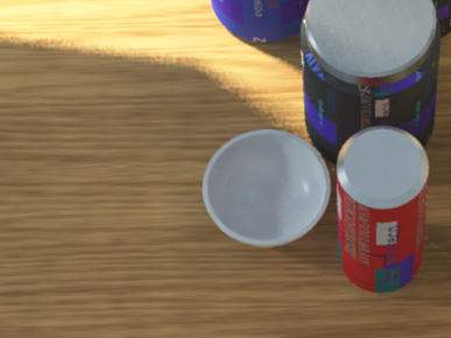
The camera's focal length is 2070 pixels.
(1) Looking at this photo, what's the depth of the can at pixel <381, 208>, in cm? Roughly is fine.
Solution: 118 centimetres
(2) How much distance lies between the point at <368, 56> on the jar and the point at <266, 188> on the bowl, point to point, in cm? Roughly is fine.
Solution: 14 centimetres
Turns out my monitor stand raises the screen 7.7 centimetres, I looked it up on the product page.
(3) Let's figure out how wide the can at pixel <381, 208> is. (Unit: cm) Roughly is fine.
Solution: 5 centimetres
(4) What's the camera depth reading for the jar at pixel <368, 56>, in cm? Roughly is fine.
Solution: 122 centimetres
